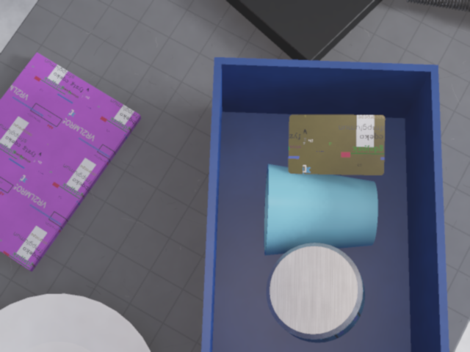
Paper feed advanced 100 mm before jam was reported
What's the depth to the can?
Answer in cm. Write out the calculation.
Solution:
Physical size: about 8.7 cm
Opposite edges: (280, 257), (351, 328)
Size in the image = sqrt((351 - 280)^2 + (328 - 257)^2) = 100 px
Focal length: about 870 px
Distance = focal length * physical size / size in the image = 870 * 8.7 / 100 = 75.7 cm
